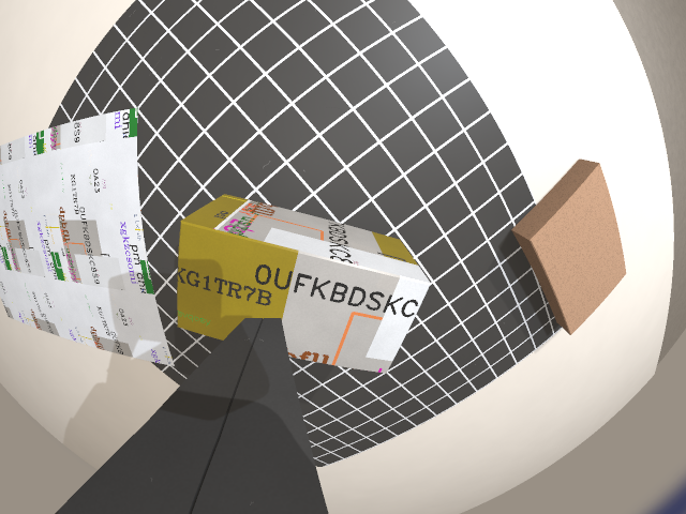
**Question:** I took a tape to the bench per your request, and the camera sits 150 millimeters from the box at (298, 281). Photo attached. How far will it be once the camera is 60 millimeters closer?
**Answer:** 90 millimeters

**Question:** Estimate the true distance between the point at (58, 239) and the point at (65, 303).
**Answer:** 86 millimeters

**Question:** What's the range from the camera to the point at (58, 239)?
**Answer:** 201 millimeters

